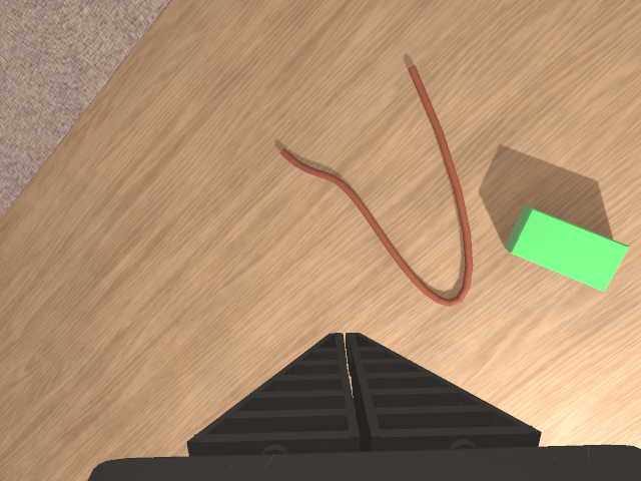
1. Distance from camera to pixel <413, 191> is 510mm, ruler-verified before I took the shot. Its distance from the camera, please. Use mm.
510mm
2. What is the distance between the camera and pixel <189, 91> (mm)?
557mm
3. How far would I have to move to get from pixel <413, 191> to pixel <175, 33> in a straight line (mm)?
338mm
